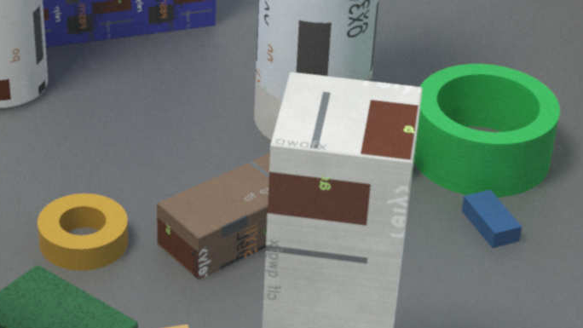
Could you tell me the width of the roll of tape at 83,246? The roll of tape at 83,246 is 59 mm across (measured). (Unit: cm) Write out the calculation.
Actual span ≈ 5.9 cm (given)
No estimate is needed, so the answer is 5.9 cm.
